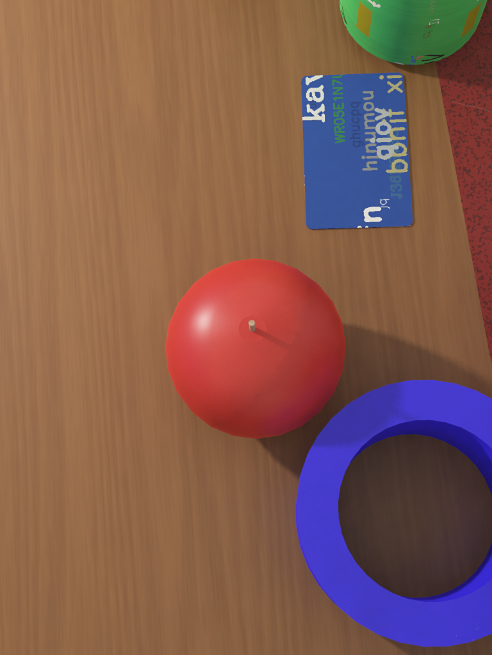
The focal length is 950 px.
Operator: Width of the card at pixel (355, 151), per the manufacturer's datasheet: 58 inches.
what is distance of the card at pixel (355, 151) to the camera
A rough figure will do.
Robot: 19 inches
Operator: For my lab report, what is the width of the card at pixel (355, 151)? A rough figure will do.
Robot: That 58 inches doesn't fit this picture. I'd estimate 2 inches.
